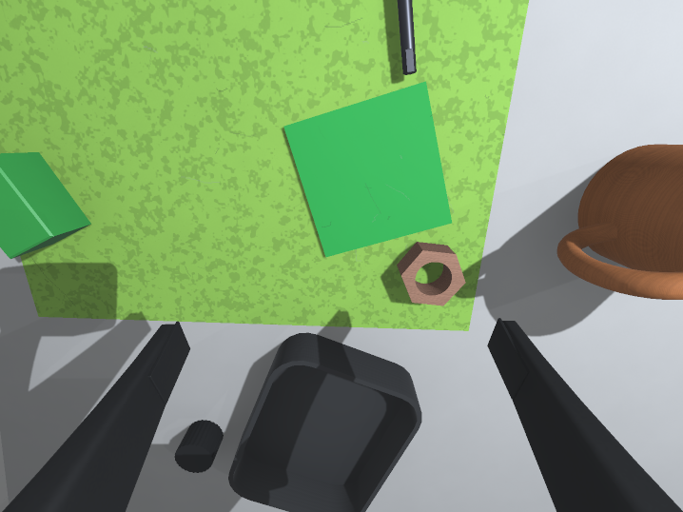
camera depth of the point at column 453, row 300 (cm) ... 20.9
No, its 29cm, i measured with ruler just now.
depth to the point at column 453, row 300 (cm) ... 29
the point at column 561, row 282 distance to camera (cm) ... 28.4
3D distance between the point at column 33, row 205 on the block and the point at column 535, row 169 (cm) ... 36.5
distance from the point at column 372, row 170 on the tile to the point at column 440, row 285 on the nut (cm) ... 10.8
